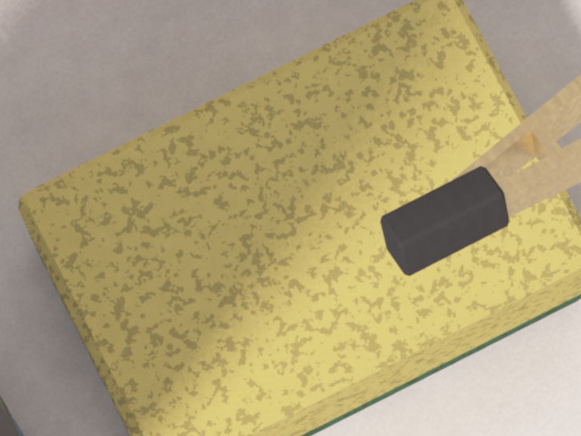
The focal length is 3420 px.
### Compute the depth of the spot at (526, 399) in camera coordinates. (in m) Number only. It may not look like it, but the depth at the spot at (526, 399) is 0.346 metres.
0.346

